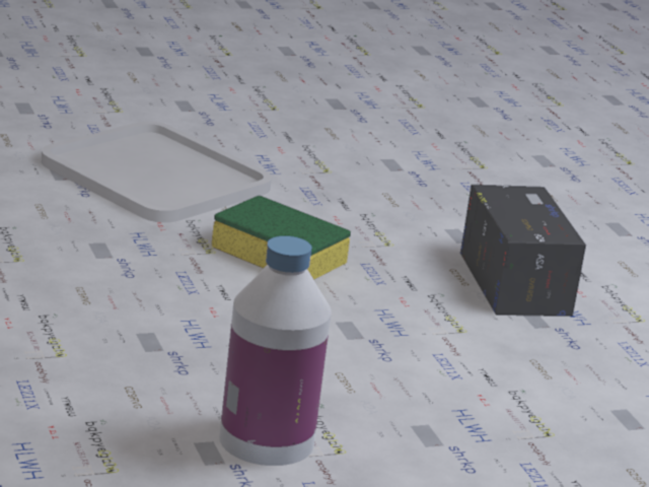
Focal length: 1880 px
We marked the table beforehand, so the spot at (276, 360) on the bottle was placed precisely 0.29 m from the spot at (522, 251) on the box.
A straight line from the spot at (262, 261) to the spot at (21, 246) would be 0.17 m long.
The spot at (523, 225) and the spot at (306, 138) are 0.32 m apart.
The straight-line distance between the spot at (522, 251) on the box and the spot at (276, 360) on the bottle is 0.29 m.
